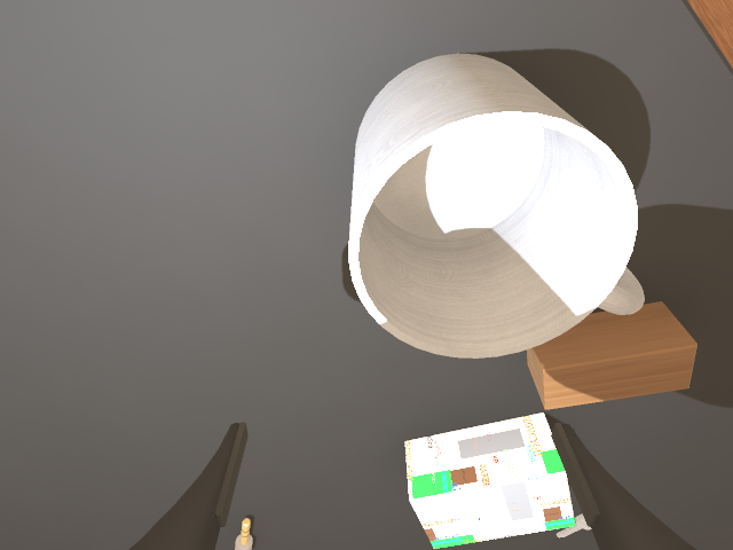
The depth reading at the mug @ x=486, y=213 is 22cm.
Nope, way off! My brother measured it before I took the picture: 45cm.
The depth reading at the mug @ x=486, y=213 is 45cm.
